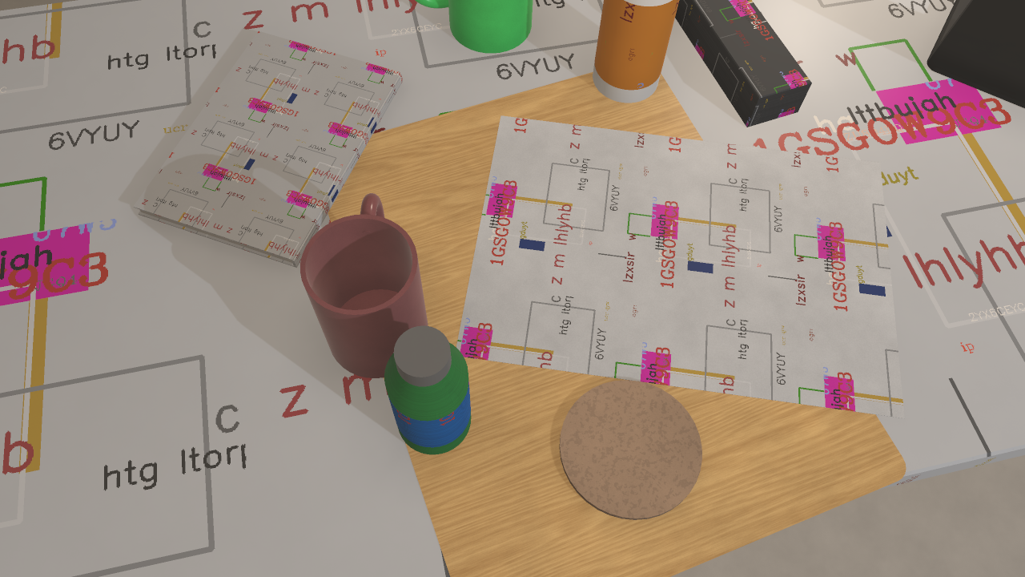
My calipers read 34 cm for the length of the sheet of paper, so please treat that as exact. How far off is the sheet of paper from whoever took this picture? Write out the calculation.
Physical span = 34.0 cm (given)
Edges: (478, 233), (892, 290)
Apparent span = √((892 − 478)² + (290 − 233)²) = 418 px
Focal length ≈ 820 px
Depth = focal length × physical span ÷ apparent span = 820 × 34.0 ÷ 418 = 66.7 cm
